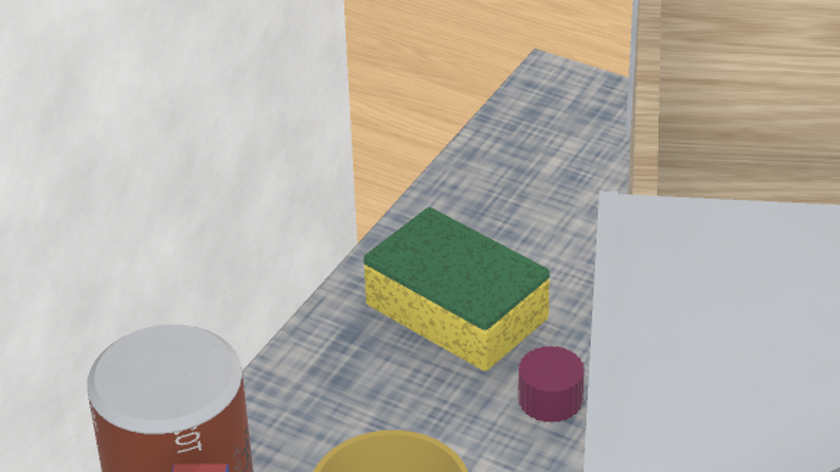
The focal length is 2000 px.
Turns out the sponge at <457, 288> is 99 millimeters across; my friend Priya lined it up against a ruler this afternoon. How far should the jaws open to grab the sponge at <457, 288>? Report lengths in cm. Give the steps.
Real span = 9.9 cm (given)
Answer: 9.9 cm
